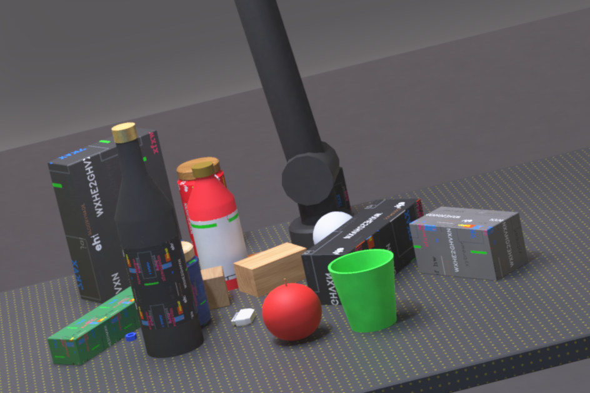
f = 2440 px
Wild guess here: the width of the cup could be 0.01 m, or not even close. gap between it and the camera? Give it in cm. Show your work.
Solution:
True span ~ 7.0 cm
Edges: (339, 295), (394, 286)
Span in pixels = sqrt((394 - 339)**2 + (295 - 286)**2) = 56 px
Distance from the camera = focal length * true span / span in pixels = 2440 * 7.0 / 56 = 305.0 cm
